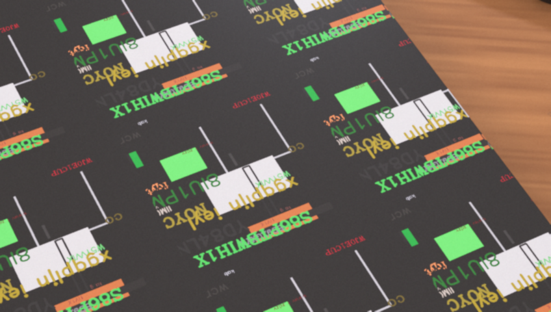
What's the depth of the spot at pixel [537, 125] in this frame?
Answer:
45.6 centimeters.
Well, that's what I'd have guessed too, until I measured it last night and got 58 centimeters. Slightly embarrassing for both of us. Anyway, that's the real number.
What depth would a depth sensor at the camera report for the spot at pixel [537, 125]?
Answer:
58 centimeters.
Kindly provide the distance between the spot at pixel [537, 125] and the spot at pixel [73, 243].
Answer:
20.5 centimeters.
